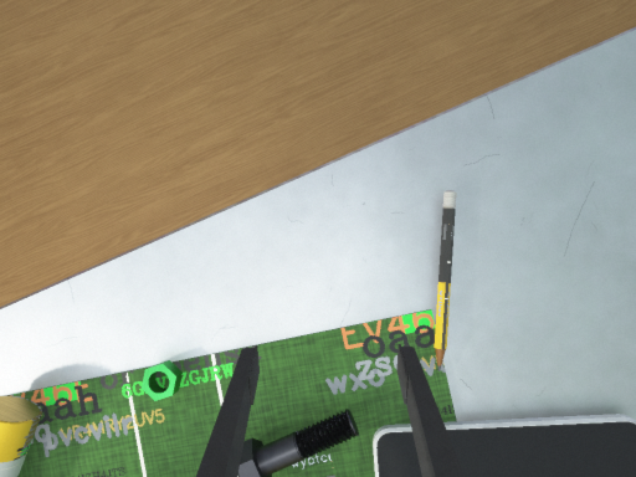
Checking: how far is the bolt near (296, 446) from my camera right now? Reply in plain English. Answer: I'd say 252 mm.
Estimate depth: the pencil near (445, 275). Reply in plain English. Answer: The depth is 262 mm.
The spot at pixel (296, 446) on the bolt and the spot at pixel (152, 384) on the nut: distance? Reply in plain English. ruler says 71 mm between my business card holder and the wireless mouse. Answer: Somewhere around 94 mm.
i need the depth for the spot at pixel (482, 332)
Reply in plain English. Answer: The camera is 268 mm from the spot at pixel (482, 332).
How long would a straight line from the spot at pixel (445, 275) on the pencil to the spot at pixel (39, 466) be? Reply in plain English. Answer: roughly 273 mm
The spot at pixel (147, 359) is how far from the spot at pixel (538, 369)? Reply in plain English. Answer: approx 233 mm
